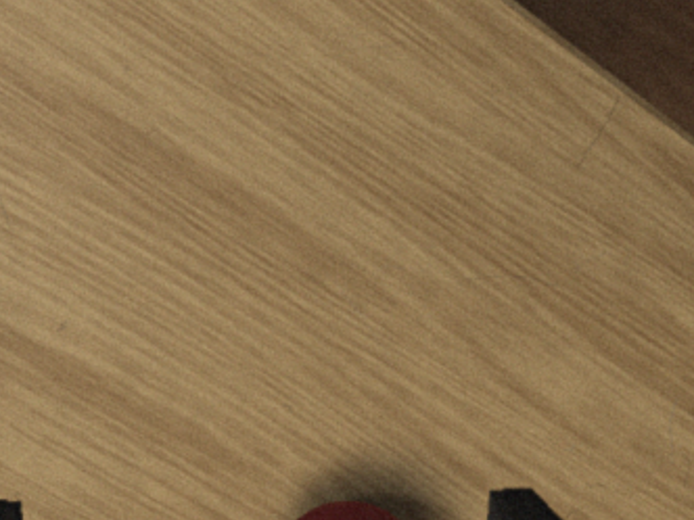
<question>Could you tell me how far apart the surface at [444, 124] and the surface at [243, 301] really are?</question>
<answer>about 6.9 cm</answer>
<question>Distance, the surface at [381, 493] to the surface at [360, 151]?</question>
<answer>about 9.8 cm</answer>
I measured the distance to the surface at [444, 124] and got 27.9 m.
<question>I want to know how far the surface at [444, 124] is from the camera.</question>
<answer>It looks closer to 27.9 cm, so I'd double-check that 27.9 m.</answer>
